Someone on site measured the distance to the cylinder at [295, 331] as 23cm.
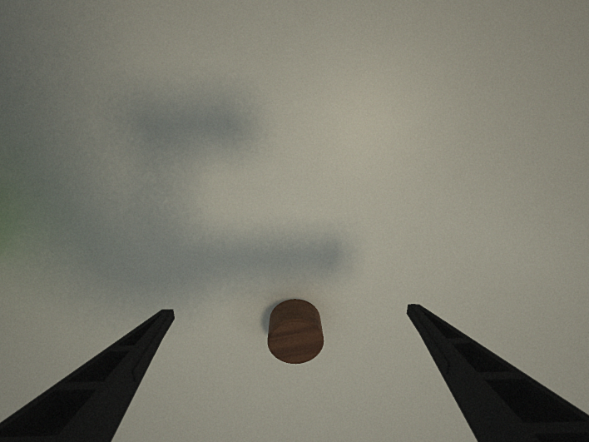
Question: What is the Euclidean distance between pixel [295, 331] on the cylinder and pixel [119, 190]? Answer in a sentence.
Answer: I get 18.4cm.

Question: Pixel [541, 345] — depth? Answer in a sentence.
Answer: The camera is 27.9cm from pixel [541, 345].

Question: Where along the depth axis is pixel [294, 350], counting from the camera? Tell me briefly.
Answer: Depth: 23.7cm.

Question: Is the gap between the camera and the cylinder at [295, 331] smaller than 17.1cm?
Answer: no

